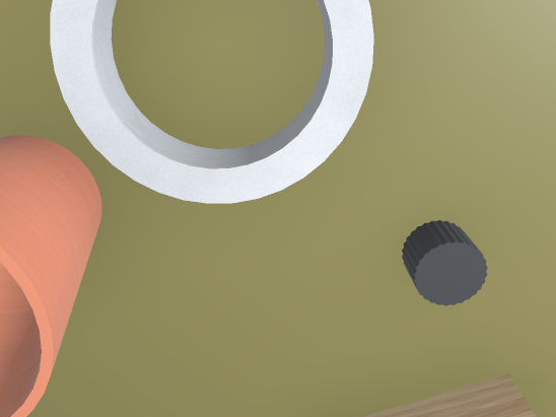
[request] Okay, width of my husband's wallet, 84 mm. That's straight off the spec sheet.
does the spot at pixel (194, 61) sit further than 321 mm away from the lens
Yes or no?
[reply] no
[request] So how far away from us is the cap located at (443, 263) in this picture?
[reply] ~206 mm
